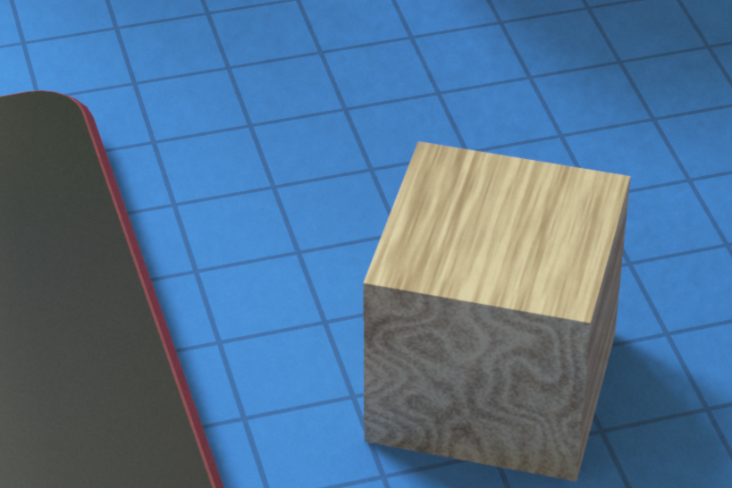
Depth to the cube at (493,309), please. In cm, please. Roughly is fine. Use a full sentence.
Relative to the camera, the cube at (493,309) sits at a depth of 34 cm.
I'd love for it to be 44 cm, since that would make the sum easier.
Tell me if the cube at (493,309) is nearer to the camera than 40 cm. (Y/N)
Y
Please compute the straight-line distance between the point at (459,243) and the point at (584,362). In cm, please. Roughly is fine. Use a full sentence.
The direct distance between the point at (459,243) and the point at (584,362) works out to 3 cm.
